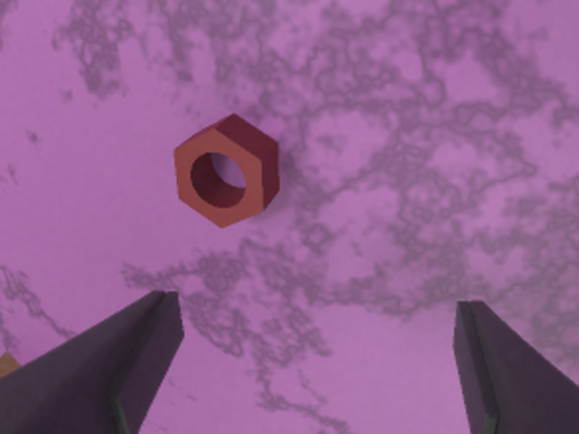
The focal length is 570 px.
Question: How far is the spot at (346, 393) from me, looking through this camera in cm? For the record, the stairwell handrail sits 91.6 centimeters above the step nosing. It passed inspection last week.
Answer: Looks like 24.3 centimeters.

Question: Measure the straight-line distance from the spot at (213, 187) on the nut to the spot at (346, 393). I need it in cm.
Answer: About 11 centimeters apart.

